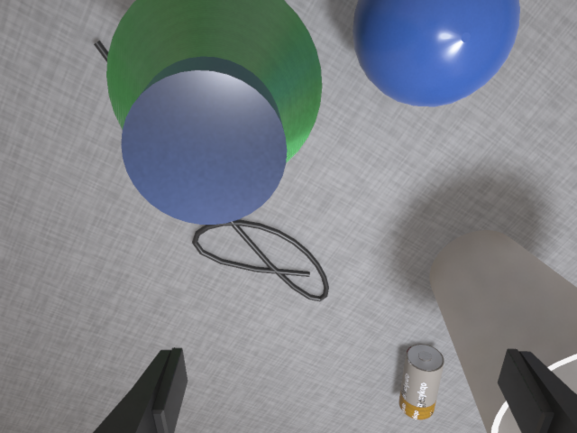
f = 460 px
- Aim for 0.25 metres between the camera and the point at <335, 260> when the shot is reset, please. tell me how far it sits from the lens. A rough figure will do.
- Around 0.29 metres.
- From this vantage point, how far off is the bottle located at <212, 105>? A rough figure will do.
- Around 0.08 metres.
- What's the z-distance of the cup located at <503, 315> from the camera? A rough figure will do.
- Around 0.22 metres.
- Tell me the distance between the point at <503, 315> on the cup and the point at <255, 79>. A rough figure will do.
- Around 0.19 metres.
